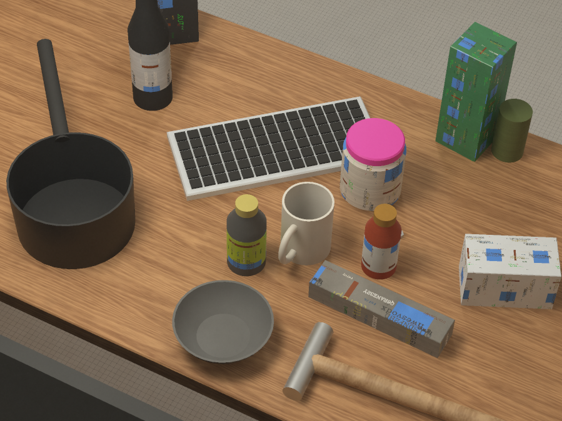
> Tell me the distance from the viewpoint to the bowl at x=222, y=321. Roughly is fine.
In camera coordinates, the bowl at x=222, y=321 has a depth of 181 centimeters.
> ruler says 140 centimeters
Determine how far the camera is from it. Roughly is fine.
Measured from the camera, the bowl at x=222, y=321 is 140 centimeters away.
